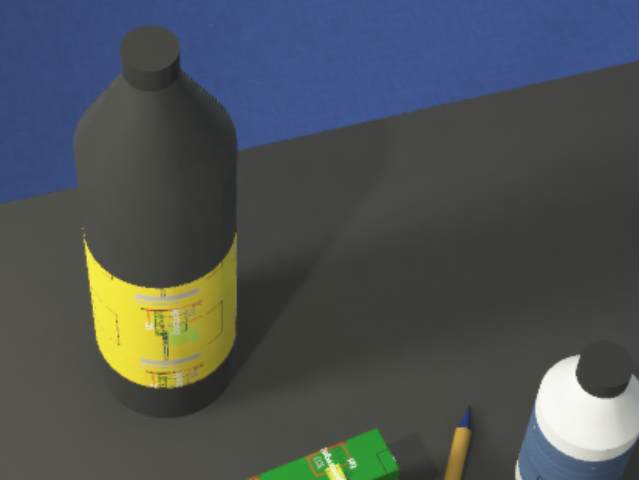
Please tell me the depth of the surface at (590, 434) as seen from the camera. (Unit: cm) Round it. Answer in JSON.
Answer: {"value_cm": 100}
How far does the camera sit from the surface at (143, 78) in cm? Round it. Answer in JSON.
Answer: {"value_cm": 87}
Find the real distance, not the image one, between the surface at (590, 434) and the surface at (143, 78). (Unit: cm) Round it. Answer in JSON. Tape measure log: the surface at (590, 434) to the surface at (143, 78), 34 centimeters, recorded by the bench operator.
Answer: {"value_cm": 34}
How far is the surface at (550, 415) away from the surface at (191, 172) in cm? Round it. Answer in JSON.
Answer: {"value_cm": 26}
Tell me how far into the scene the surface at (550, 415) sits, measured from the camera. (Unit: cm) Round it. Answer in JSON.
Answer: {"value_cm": 104}
